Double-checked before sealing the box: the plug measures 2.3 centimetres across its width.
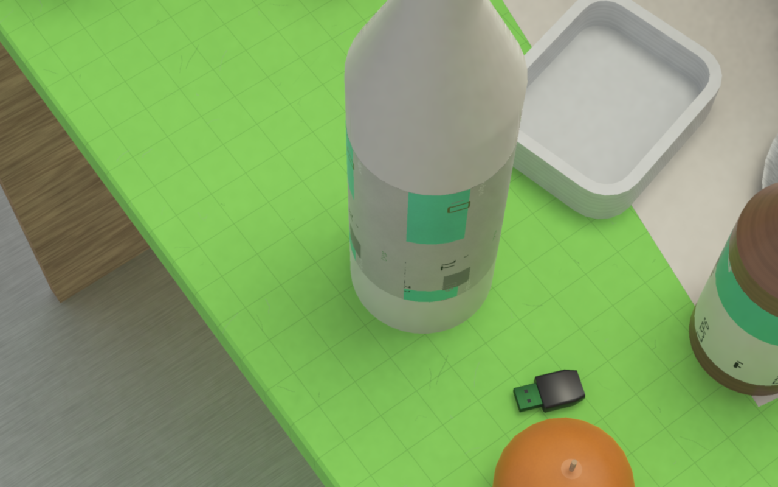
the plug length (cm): 4.2
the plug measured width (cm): 2.3
